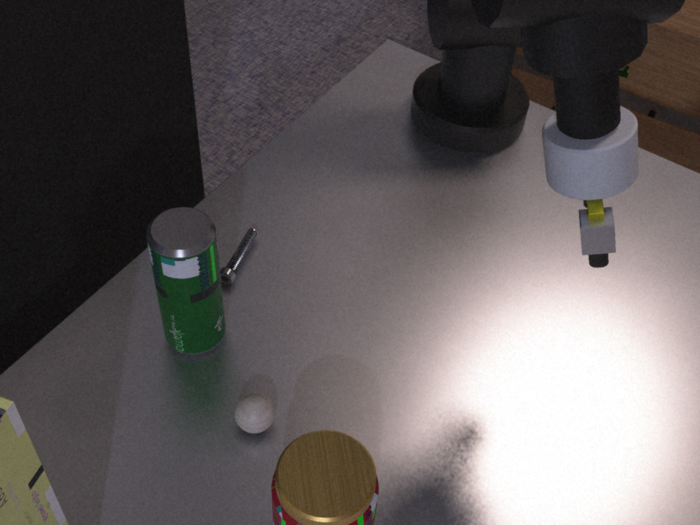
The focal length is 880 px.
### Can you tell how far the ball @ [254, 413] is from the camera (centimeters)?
Approx. 69.3 cm

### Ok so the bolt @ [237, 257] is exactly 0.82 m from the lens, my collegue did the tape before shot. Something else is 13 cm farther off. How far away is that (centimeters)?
95 cm

